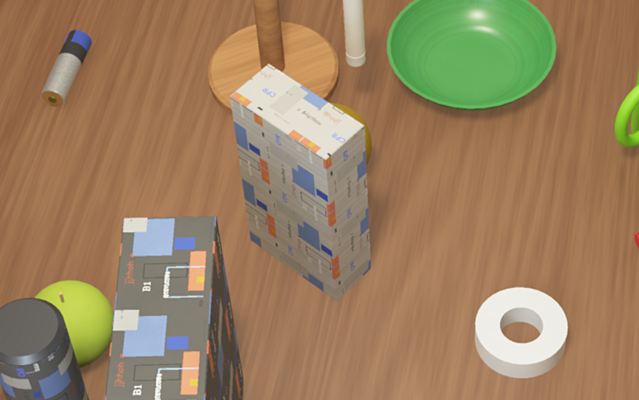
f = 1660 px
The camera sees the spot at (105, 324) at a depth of 1.202 m.
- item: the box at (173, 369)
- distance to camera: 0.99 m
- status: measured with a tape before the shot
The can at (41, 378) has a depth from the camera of 1.095 m.
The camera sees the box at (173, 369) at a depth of 0.99 m.
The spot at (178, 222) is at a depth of 1.058 m.
